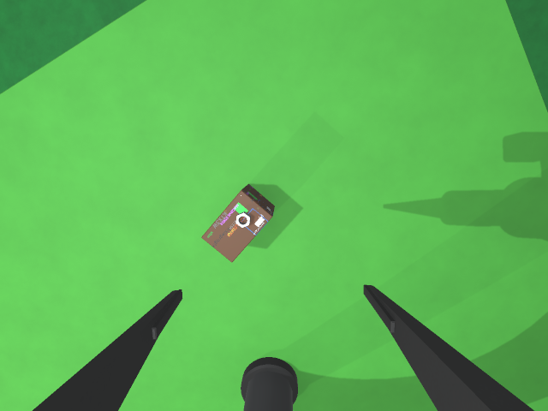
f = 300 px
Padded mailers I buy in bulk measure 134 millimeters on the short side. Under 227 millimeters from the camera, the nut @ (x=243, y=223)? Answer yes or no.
no

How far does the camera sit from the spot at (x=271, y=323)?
467 millimeters

